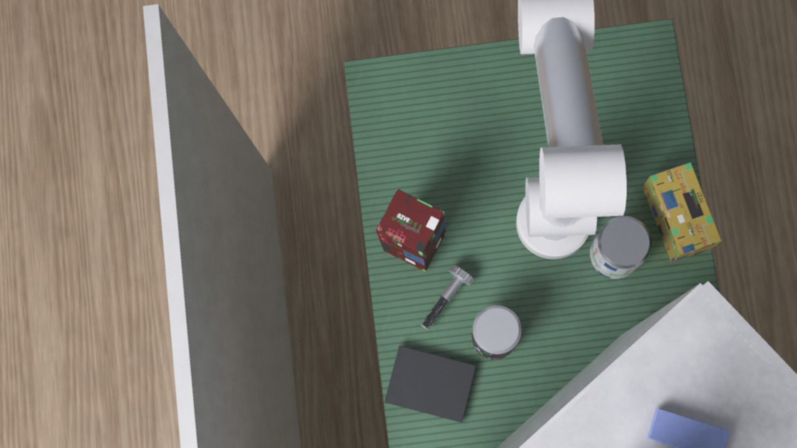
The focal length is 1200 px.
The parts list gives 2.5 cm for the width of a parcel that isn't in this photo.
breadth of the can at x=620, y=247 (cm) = 7.1
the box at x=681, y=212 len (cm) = 12.4
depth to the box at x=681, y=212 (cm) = 169.2
